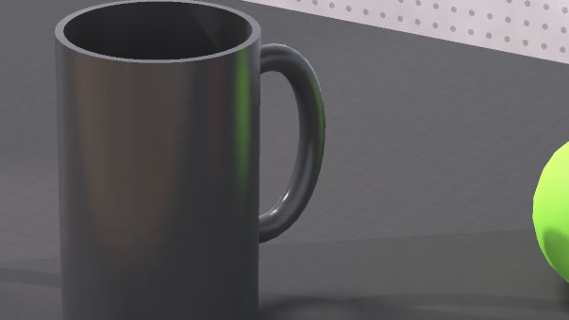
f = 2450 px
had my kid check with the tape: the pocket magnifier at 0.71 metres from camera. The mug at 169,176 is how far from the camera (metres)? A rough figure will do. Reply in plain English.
The mug at 169,176 has a depth from the camera of 0.84 metres.
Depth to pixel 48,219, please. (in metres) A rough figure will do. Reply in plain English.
The camera sees pixel 48,219 at a depth of 1.01 metres.
